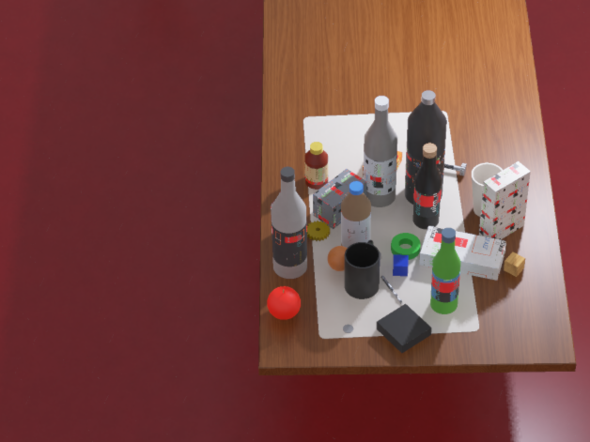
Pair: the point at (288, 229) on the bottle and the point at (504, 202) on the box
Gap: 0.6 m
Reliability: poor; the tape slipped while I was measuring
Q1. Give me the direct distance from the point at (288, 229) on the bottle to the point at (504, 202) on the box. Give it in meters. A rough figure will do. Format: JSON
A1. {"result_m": 0.5}

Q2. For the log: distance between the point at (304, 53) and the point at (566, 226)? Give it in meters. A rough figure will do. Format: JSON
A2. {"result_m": 0.9}

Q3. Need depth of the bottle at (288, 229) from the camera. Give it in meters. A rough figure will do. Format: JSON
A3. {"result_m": 3.9}

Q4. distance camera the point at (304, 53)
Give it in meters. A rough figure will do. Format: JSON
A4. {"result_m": 4.5}

